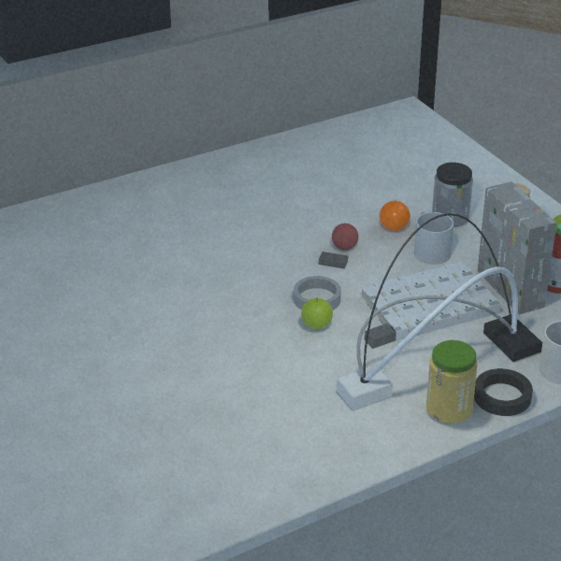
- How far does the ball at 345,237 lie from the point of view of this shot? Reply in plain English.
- The ball at 345,237 sits about 9.2 ft away.
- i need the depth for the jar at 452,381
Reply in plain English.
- Approximately 7.7 ft.
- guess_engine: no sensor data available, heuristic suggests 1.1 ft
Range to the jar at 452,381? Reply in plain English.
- It's 7.7 ft away.
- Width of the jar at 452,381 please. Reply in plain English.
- I'd say 0.3 ft.
